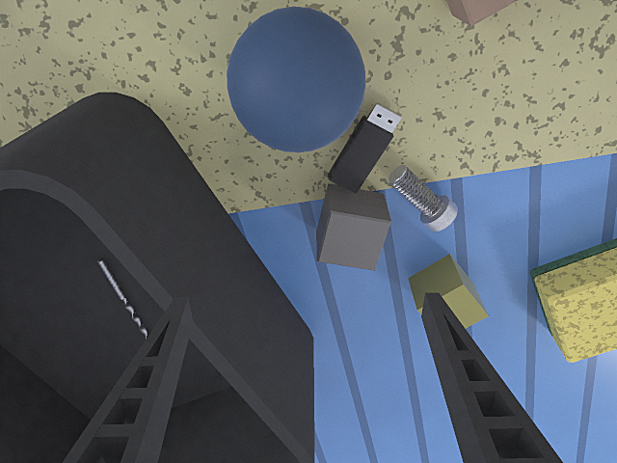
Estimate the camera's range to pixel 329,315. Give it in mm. about 303 mm
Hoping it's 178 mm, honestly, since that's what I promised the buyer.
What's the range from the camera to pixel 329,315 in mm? about 303 mm
